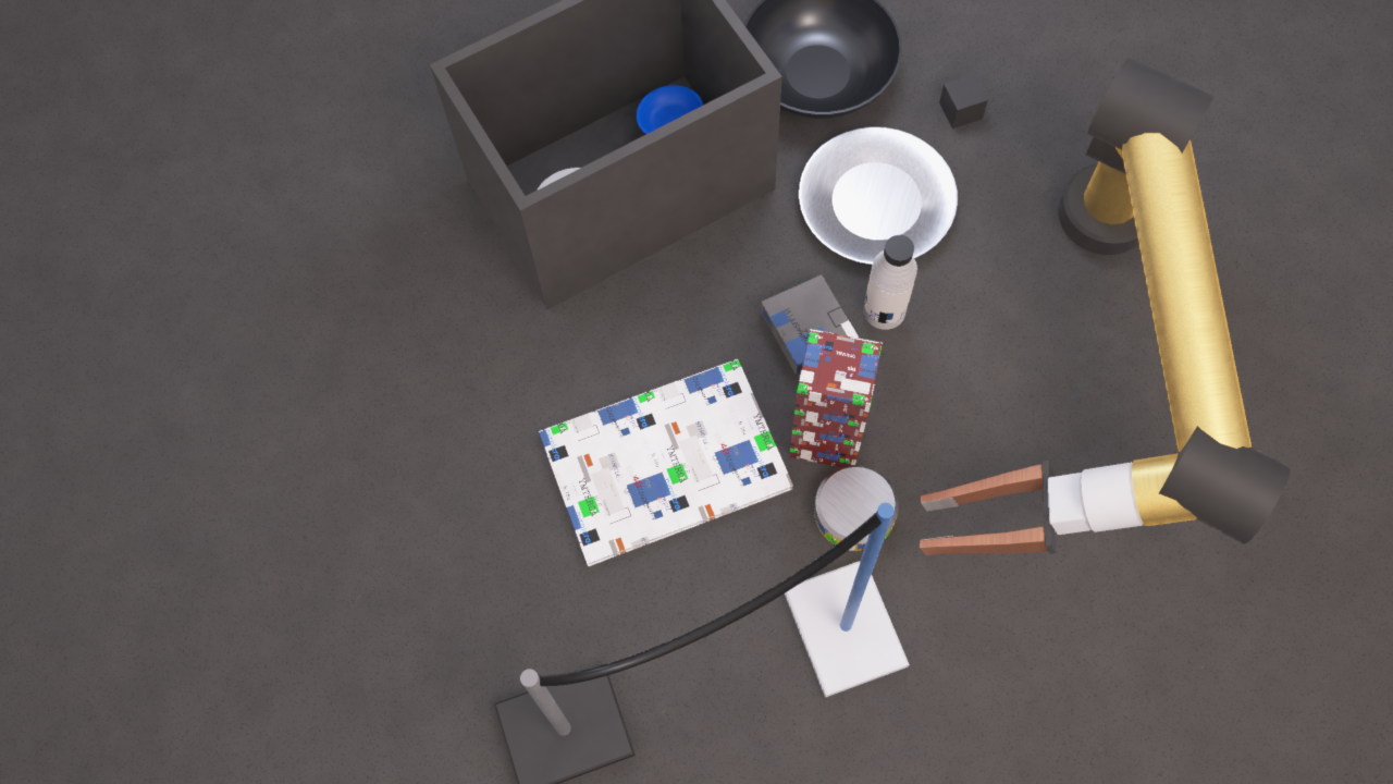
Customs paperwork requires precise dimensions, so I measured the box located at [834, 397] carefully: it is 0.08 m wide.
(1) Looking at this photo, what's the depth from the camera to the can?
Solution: The distance from the camera to the can is 1.65 m.
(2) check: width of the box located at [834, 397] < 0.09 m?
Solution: yes
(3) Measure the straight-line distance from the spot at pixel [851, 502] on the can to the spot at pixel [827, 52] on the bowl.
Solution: As the crow flies, the spot at pixel [851, 502] on the can to the spot at pixel [827, 52] on the bowl is 0.68 m.
